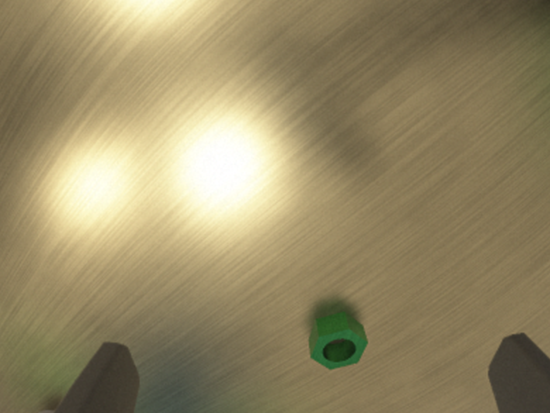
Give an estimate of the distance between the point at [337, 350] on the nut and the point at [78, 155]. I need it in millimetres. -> 157 mm.
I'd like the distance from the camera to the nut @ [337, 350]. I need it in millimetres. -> 180 mm.
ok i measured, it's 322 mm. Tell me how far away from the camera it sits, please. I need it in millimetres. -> 322 mm.
